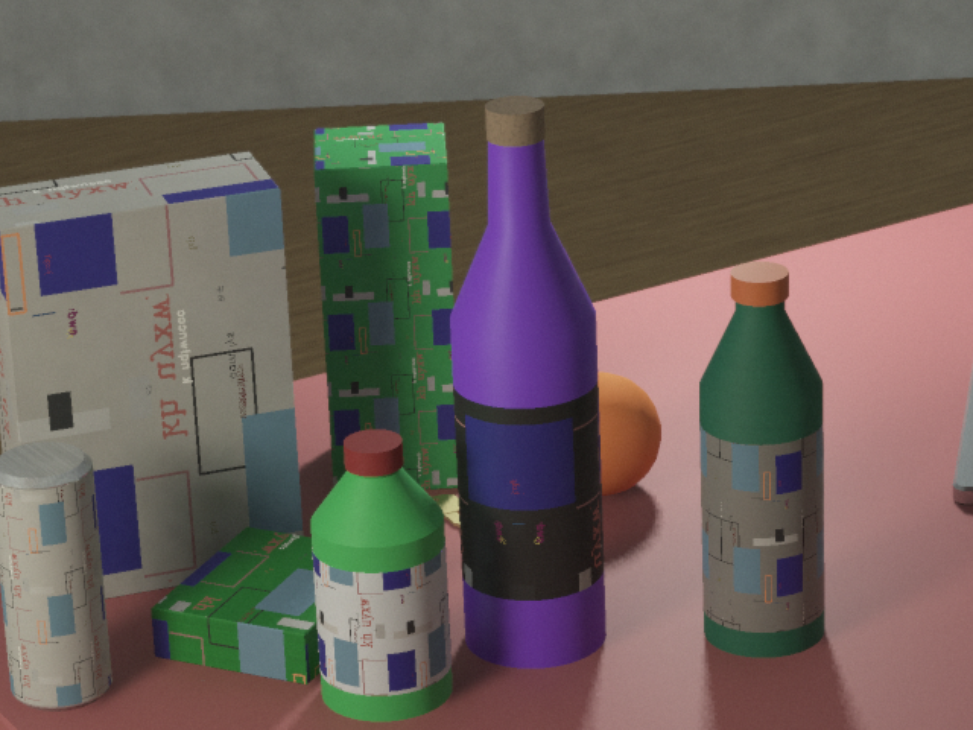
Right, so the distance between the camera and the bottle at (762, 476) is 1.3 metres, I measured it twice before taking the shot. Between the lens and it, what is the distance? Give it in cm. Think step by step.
Distance from the camera ≈ 130.0 cm (given)
Answer: 130.0 cm
